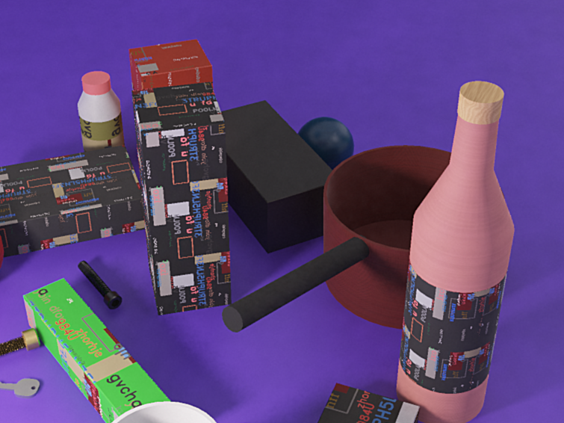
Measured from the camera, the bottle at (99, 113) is 110.2 cm away.
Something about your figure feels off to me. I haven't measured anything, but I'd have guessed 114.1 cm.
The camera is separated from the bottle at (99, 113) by 110.2 cm.
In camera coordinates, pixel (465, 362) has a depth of 80.2 cm.
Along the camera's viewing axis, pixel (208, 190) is 88 cm out.
